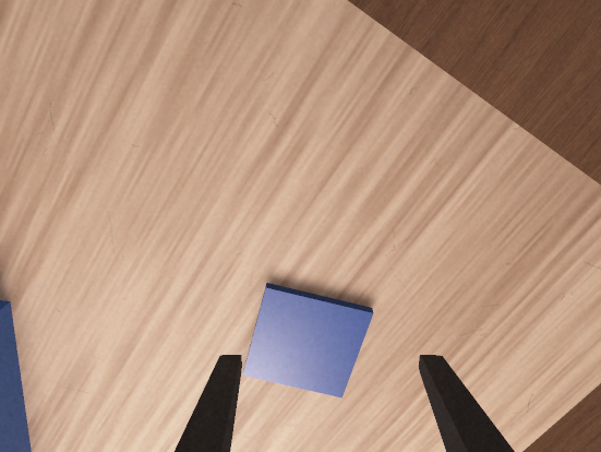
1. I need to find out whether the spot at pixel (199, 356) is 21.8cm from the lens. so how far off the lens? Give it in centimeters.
21.9
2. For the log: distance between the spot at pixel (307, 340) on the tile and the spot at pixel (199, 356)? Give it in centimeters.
5.4
